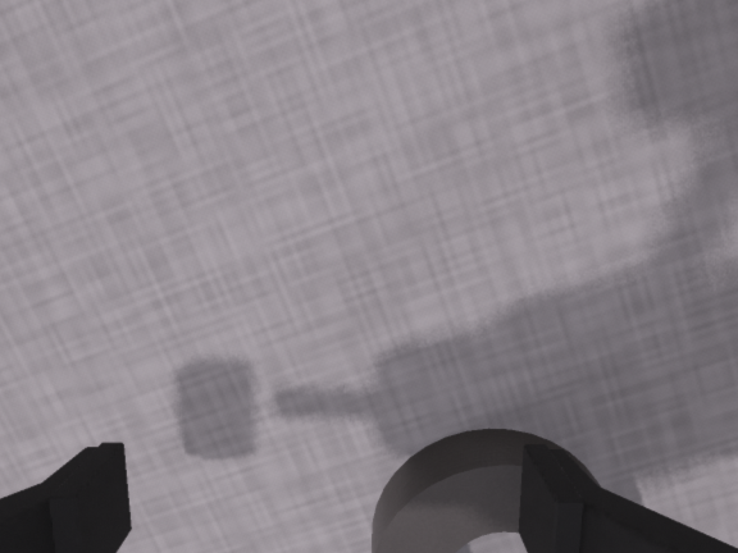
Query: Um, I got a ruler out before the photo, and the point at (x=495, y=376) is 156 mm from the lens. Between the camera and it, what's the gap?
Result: 156 mm
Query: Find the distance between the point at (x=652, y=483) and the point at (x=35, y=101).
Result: 197 mm
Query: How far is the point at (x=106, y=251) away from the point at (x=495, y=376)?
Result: 111 mm
